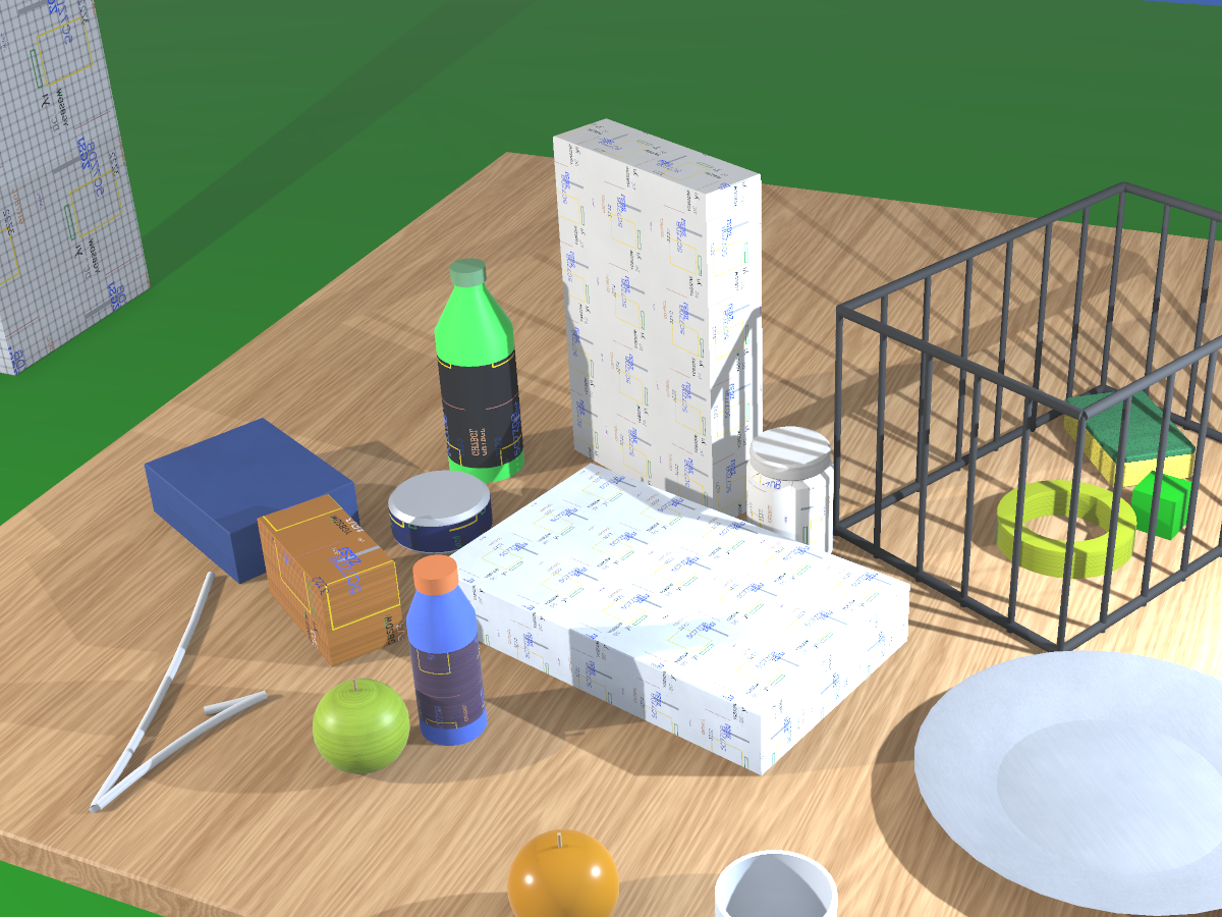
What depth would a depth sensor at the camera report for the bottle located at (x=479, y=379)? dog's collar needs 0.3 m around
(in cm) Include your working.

Actual size ≈ 6.5 cm
Edges: (439, 374), (515, 367)
Size in the image = √((515 - 439)² + (374 - 367)²) = 76 px
Focal length ≈ 1780 px
Distance from the camera = focal length · actual size / size in the image = 1780 · 6.5 / 76 = 152.2 cm
